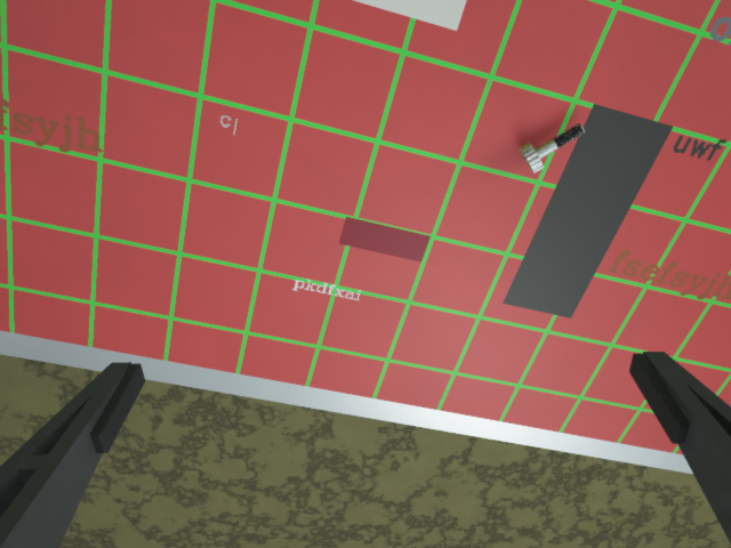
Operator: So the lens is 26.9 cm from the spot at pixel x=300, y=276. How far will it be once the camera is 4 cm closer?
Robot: 22.9 cm
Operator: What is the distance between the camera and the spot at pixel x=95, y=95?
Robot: 22.6 cm
